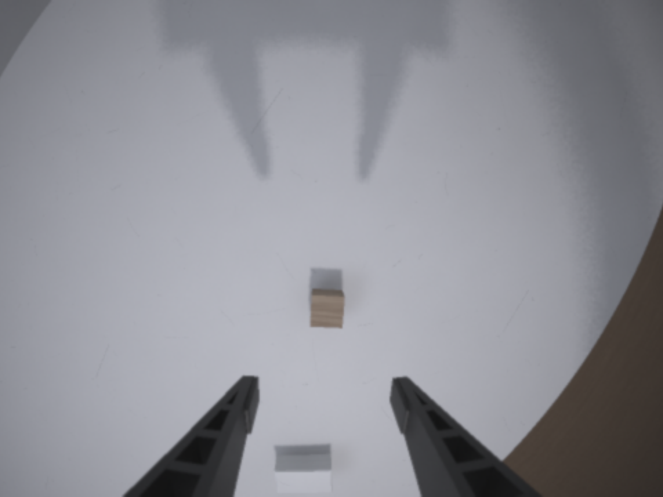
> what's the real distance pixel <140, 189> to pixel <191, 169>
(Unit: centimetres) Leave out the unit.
4.5
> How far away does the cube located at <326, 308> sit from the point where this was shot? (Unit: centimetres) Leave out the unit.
22.2
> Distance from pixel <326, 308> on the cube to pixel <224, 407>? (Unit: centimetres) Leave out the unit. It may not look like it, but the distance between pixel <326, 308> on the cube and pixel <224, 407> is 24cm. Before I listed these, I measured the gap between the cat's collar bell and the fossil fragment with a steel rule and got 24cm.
24
